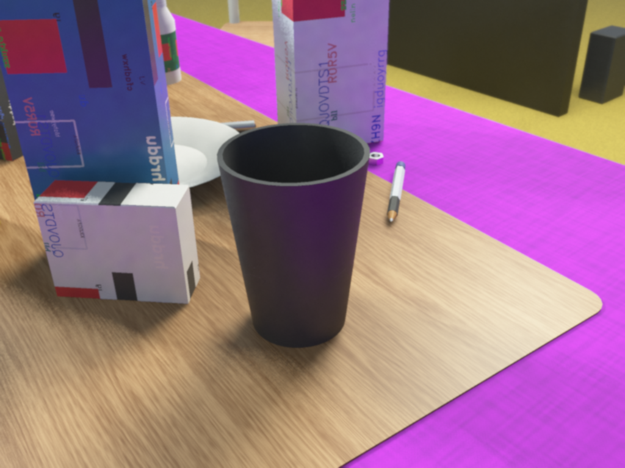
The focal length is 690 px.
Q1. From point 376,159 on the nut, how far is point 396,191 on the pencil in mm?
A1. 68 mm or so.

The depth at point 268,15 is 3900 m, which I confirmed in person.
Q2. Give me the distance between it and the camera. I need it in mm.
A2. I think there's been a mix-up: it looks like 3903 mm, not 3900 m.

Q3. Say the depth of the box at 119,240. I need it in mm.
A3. Close to 420 mm.

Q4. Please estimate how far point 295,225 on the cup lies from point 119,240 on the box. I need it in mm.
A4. Around 130 mm, point to point.

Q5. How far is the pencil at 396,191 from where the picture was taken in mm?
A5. It's roughly 552 mm from the lens.

